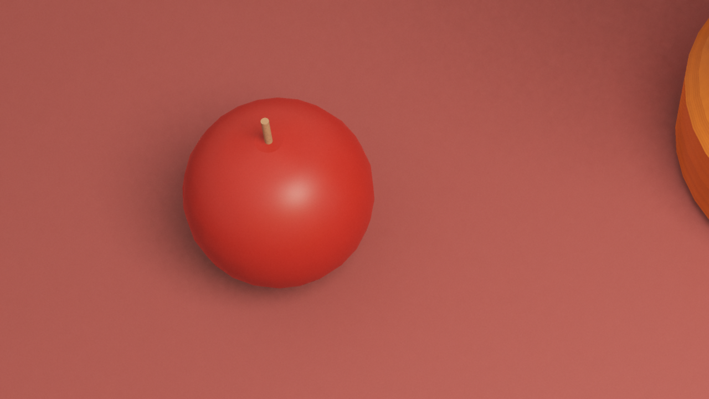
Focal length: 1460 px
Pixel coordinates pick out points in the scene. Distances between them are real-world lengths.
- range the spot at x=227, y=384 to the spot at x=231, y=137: 7.9 centimeters
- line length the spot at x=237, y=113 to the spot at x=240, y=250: 4.4 centimeters
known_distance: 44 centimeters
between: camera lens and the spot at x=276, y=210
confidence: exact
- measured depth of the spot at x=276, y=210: 44 centimeters
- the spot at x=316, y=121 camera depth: 45.5 centimeters
